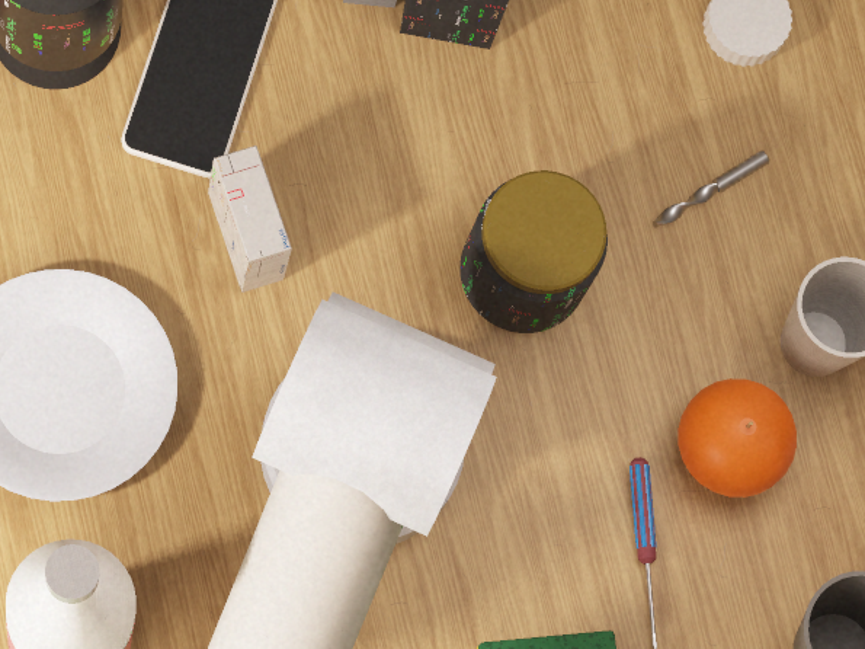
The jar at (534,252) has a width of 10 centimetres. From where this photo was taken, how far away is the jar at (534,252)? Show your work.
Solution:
Real size = 10.0 cm (from the question)
Endpoints: (475, 222), (592, 281)
Size in pixels = √((592 - 475)² + (281 - 222)²) = 131 px
Focal length ≈ 3390 px
Distance = focal length × real size / size in pixels = 3390 × 10.0 / 131 = 258.8 cm
